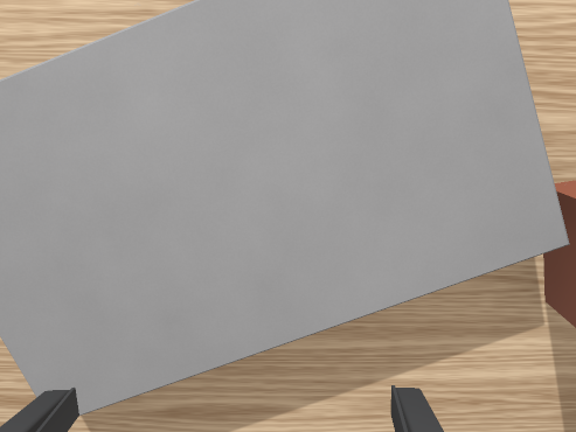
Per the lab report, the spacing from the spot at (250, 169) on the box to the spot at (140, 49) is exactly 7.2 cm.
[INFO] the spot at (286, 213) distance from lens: 24.4 cm.
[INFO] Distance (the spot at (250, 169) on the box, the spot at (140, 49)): 7.2 cm.
